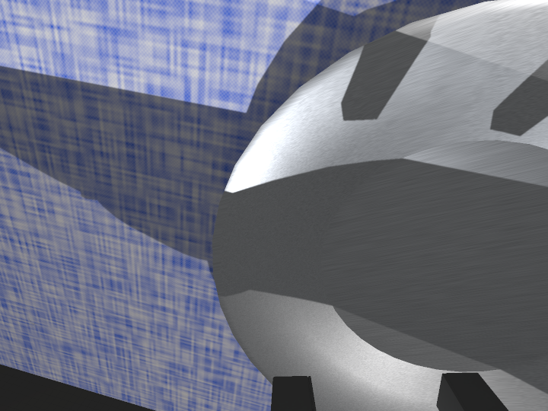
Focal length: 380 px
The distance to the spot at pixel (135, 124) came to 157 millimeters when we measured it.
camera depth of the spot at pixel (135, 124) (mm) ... 157
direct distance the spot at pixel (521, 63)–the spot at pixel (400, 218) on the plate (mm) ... 64
